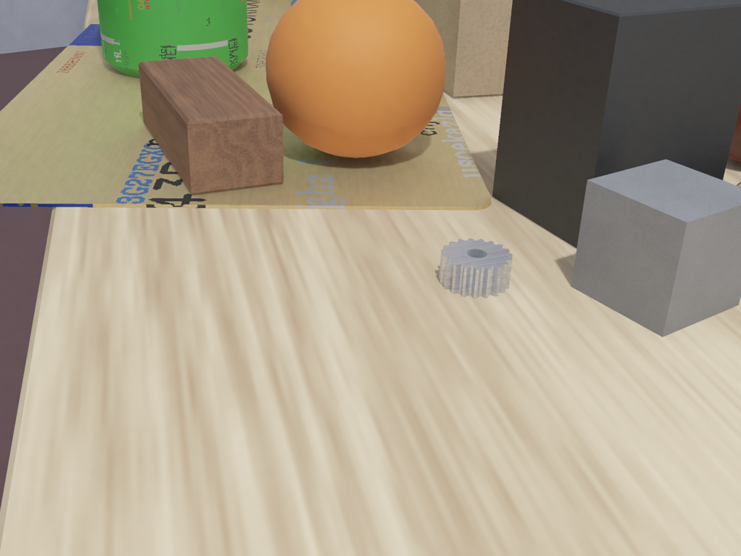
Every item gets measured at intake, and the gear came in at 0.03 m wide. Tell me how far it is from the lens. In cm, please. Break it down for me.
True size = 3.0 cm (as stated)
Endpoints: (439, 265), (510, 271)
Size in the image = √((510 − 439)² + (271 − 265)²) = 71 px
Focal length ≈ 890 px
Distance from the camera = focal length × true size / size in the image = 890 × 3.0 / 71 = 37.6 cm
